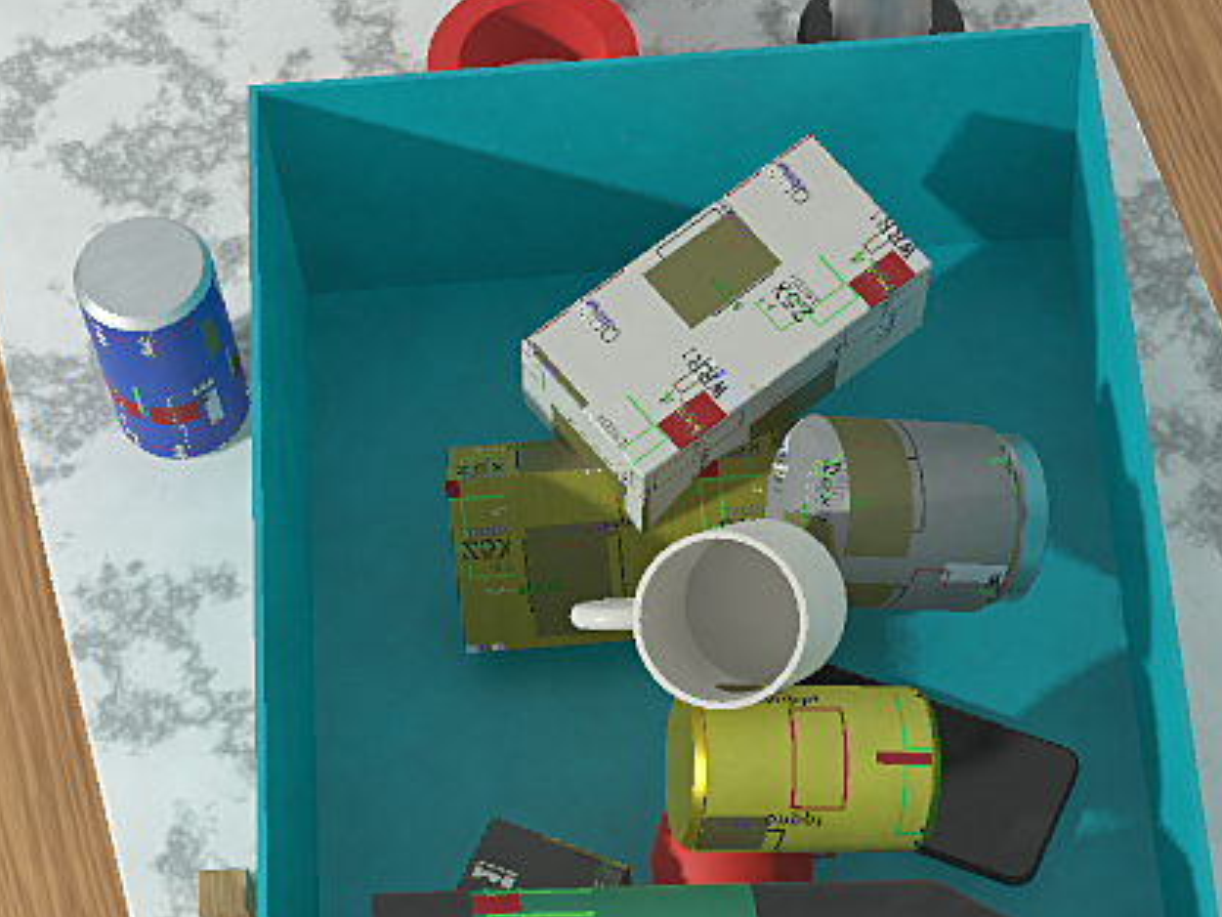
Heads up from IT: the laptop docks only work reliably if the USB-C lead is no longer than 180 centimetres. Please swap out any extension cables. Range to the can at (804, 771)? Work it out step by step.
Real size ~ 7.2 cm
Edges: (802, 687), (802, 851)
Size in the image = 851 - 687 = 164 px
Focal length ~ 3830 px
Depth = focal length * real size / size in the image = 3830 * 7.2 / 164 = 168.1 cm
